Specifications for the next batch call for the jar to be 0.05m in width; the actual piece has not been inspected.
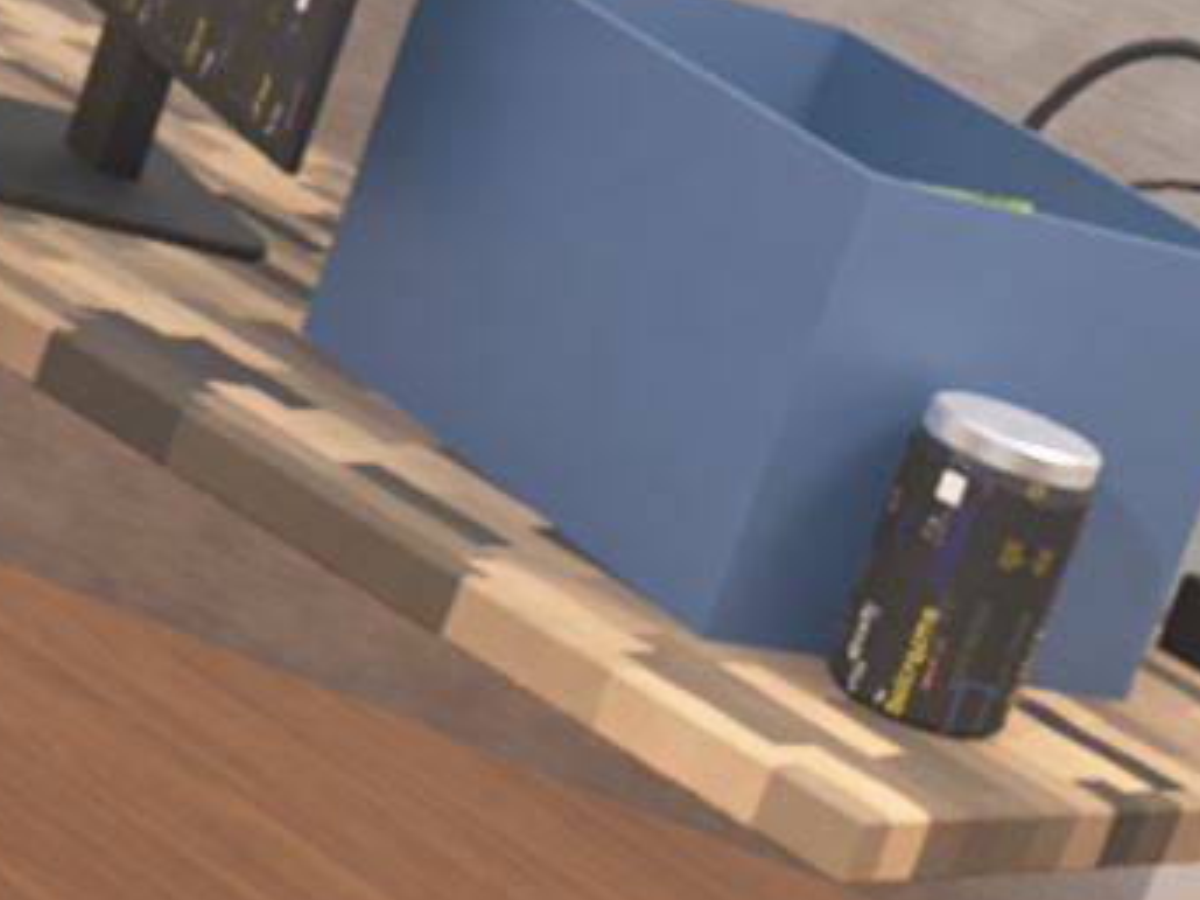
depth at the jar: 2m
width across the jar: 0.08m
